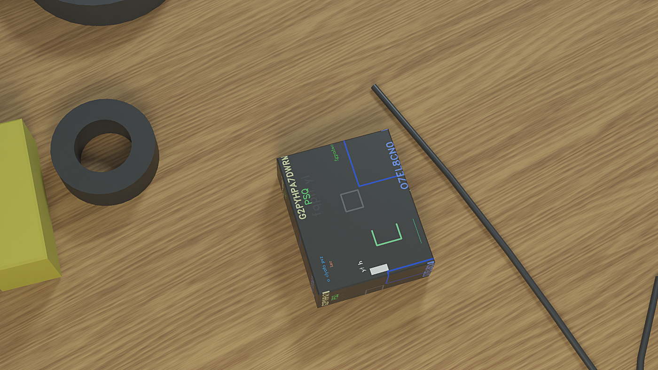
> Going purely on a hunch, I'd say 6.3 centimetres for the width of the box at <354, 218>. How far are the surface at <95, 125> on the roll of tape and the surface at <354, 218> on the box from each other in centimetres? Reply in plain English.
15.8 centimetres or so.
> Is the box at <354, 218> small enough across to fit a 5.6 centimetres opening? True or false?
False
